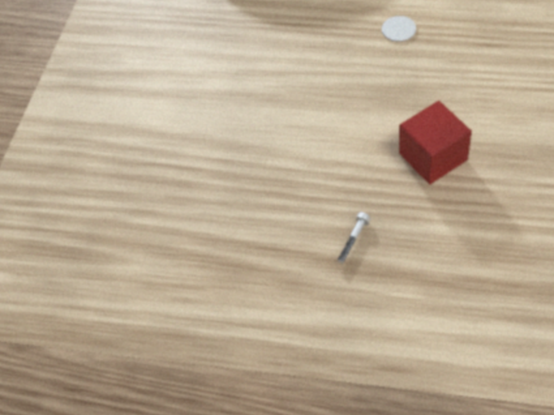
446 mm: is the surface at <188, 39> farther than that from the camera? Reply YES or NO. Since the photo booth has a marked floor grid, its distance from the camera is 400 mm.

NO

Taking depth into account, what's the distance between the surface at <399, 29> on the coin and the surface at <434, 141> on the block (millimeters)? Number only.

95

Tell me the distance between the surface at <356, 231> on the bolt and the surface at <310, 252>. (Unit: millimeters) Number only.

22

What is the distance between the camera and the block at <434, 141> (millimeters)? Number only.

312

